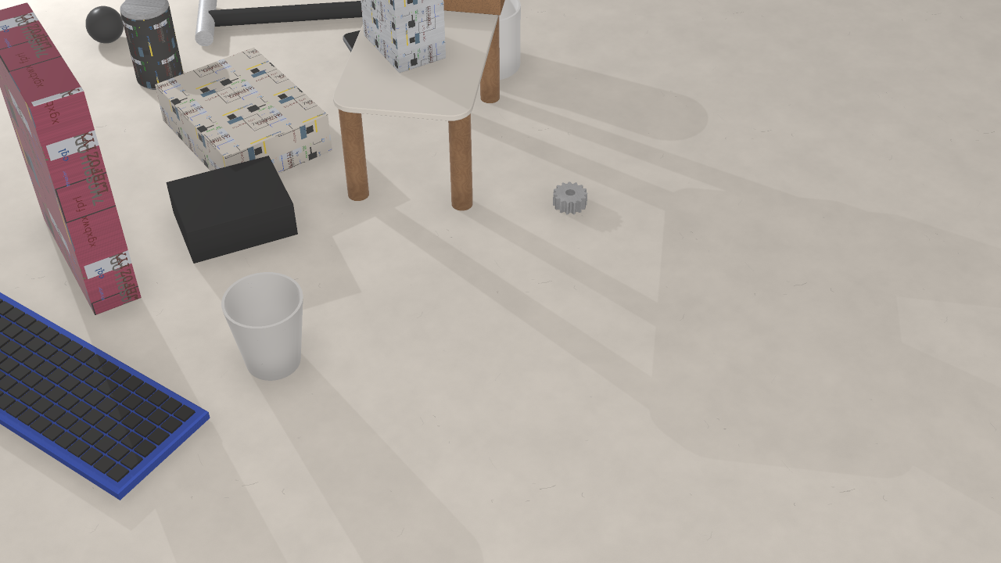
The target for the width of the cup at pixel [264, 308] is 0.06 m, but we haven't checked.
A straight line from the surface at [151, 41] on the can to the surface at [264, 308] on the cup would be 0.54 m long.
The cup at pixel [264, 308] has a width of 0.08 m.
